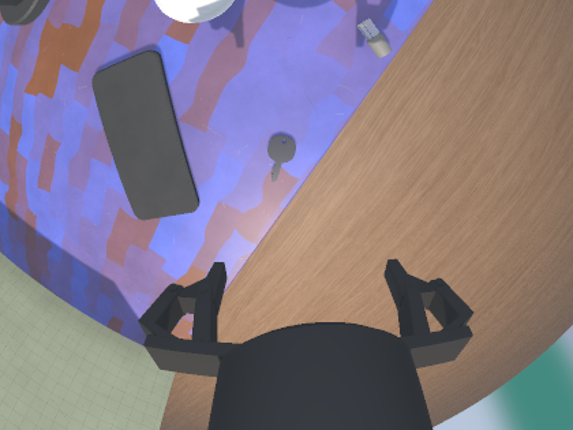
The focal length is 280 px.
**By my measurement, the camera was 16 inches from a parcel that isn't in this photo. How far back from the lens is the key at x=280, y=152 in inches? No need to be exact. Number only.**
9

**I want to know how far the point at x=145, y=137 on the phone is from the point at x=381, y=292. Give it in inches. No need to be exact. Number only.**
57

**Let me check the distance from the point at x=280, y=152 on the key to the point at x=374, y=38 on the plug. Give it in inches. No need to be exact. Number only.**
5

